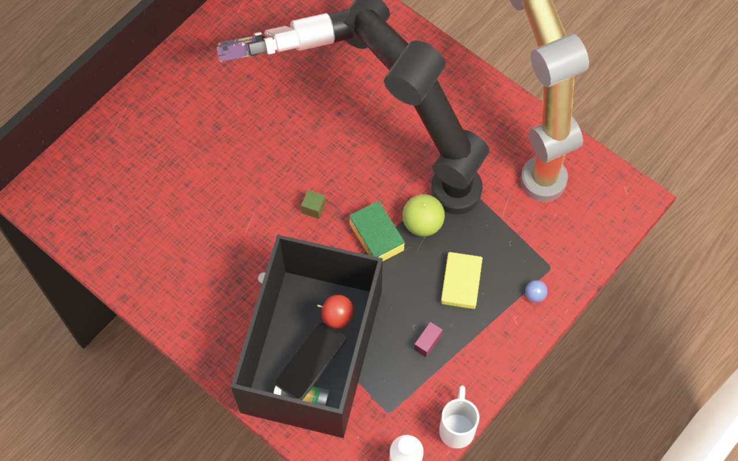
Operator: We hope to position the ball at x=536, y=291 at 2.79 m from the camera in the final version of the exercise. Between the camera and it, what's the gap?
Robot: Around 2.34 m.
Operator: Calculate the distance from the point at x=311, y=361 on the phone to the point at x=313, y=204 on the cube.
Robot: Around 0.34 m.
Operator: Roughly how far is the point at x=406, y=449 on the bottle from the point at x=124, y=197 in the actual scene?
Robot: Around 0.79 m.
